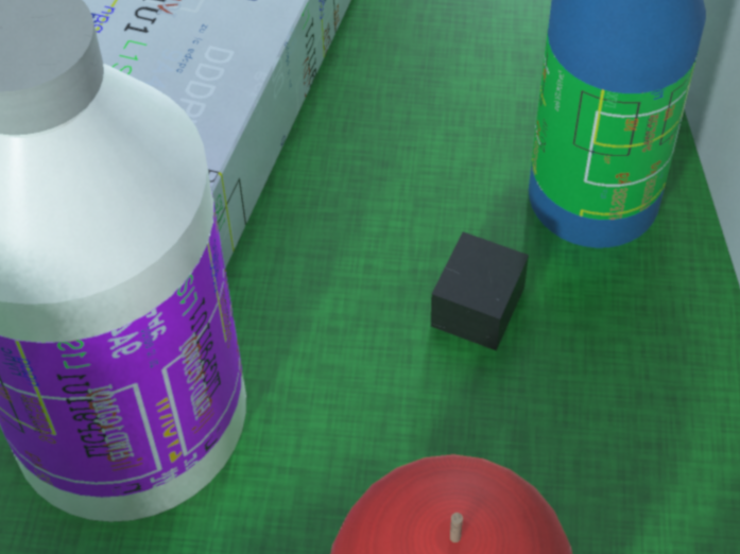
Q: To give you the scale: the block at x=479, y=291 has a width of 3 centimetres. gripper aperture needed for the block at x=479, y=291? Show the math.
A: Real size = 3.0 cm (as stated)
So the width is 3.0 cm.
